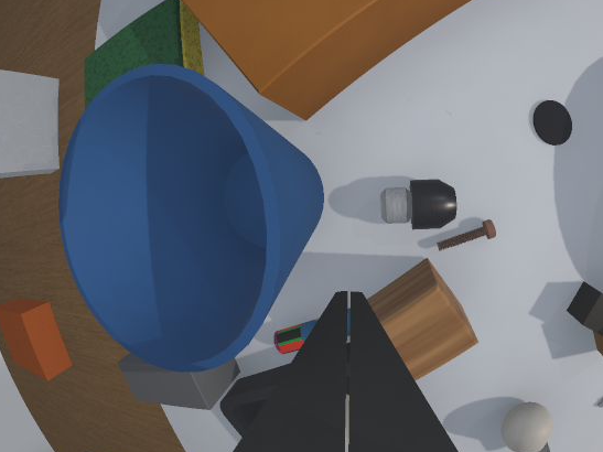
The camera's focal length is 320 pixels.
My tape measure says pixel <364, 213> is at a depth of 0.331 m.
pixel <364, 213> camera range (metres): 0.331
